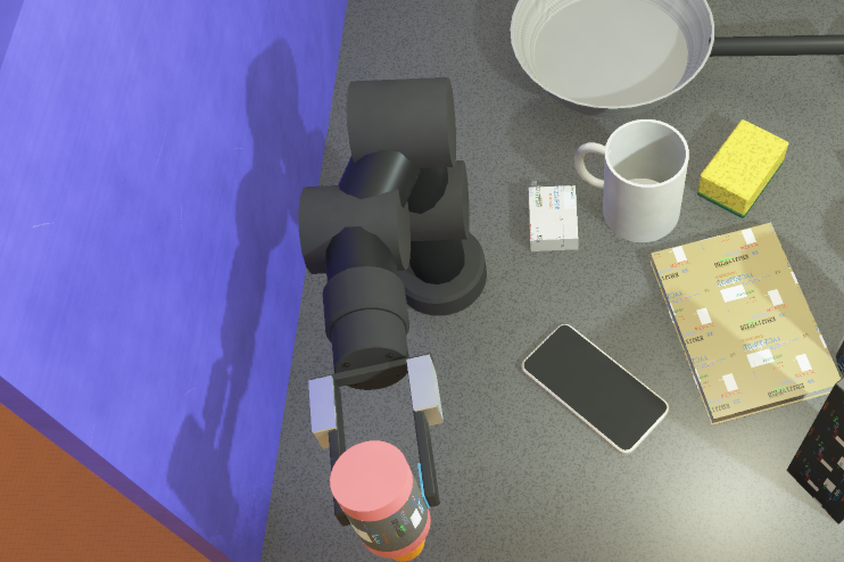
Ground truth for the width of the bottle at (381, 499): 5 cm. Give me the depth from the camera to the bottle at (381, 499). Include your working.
Actual size ≈ 5.0 cm (from the question)
Edges: (348, 519), (416, 485)
Apparent size = √((416 - 348)² + (519 - 485)²) = 76 px
Focal length ≈ 990 px
Depth = focal length × actual size / apparent size = 990 × 5.0 / 76 = 65.1 cm
